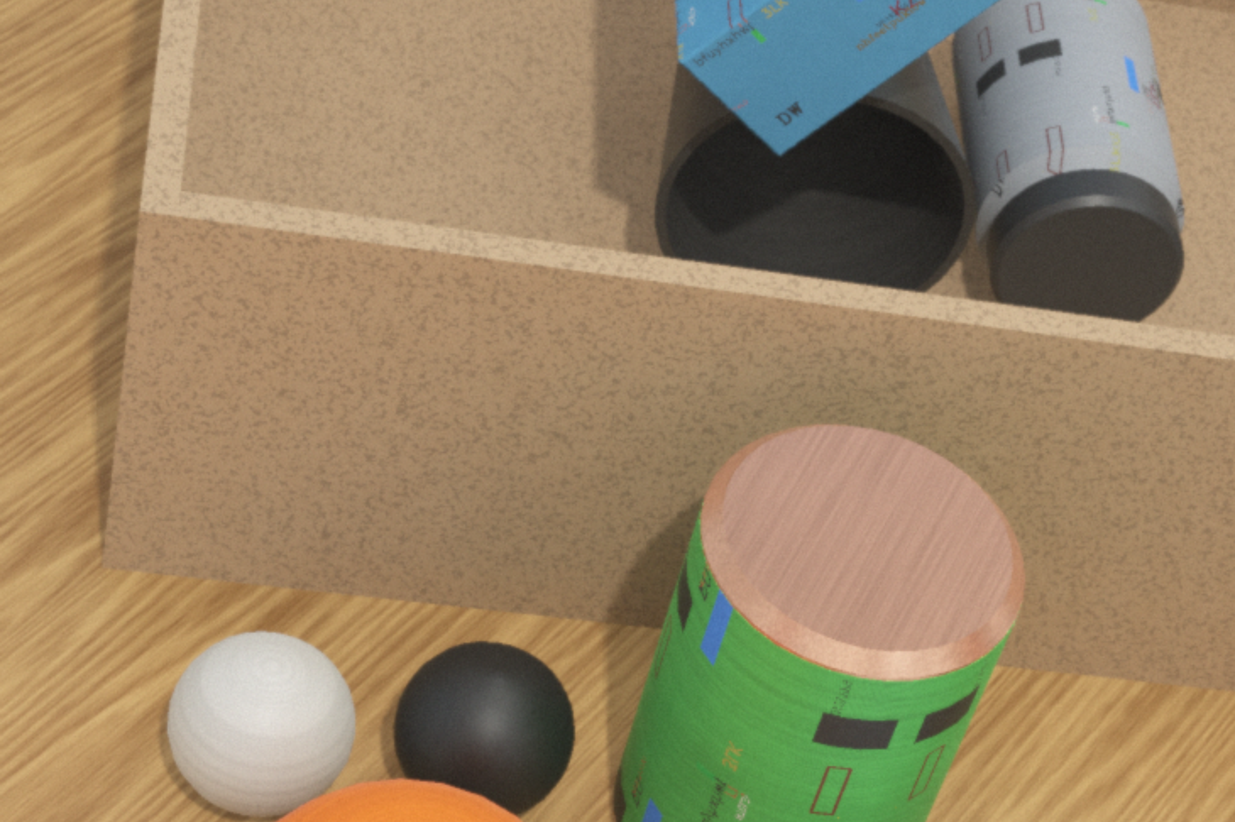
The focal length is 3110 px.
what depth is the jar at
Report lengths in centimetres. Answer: approximately 87 centimetres
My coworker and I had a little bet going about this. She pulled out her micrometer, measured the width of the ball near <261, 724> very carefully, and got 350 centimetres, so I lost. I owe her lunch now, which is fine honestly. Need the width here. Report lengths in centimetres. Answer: That 350 centimetres doesn't fit this picture. I'd estimate 4.2 centimetres.
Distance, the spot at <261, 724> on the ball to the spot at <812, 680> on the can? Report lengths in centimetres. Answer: approximately 12.9 centimetres
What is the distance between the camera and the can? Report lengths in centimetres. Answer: approximately 66.7 centimetres
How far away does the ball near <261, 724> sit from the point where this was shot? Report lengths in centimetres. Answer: approximately 70 centimetres
